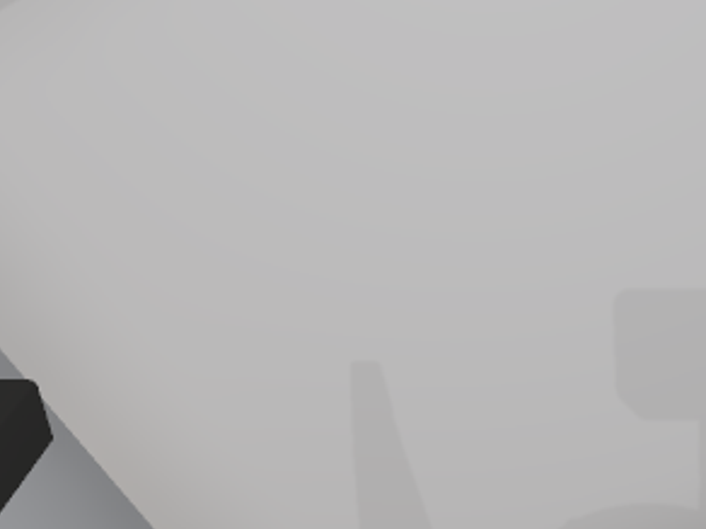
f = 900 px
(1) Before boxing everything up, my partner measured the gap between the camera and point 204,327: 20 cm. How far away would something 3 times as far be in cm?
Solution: Going by the figure you gave, it's 60 cm.
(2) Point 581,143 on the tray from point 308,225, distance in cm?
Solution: It comes to 6 cm.
